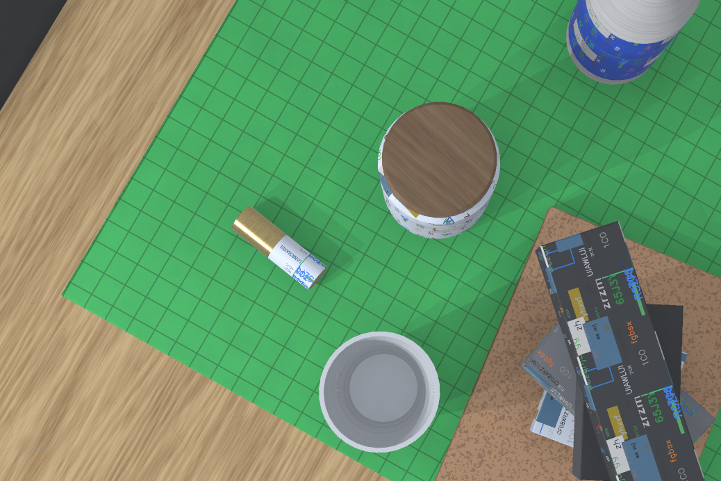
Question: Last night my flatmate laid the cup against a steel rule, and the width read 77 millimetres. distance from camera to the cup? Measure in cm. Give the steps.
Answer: Actual size ≈ 7.7 cm (your figure)
Edge pixels: (319, 392), (439, 392)
Apparent size = 439 - 319 = 120 px
Focal length ≈ 1300 px
Distance = focal length * actual size / apparent size = 1300 * 7.7 / 120 = 83.4 cm
